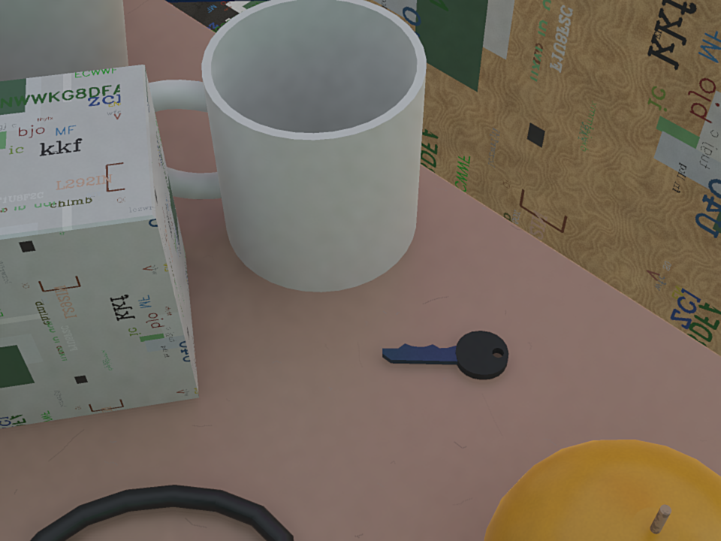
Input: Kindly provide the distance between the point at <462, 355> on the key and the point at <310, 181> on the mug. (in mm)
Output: 80
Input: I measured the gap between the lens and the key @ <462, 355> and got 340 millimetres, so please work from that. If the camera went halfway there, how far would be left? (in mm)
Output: 170
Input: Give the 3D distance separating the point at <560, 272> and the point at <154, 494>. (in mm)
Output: 165
